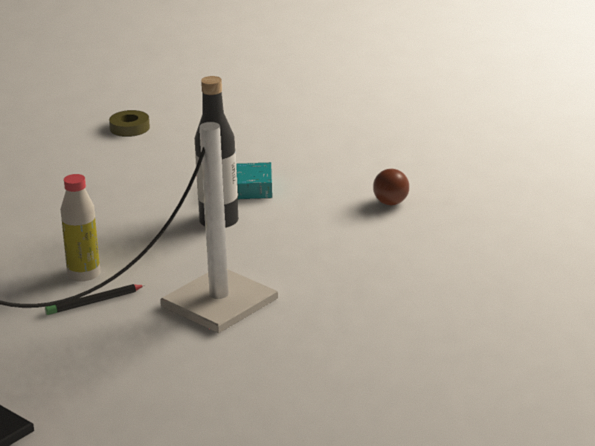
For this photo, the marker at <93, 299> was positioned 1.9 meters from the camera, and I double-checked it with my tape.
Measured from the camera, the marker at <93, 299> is 1.9 meters away.
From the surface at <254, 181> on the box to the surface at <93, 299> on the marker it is 0.3 meters.
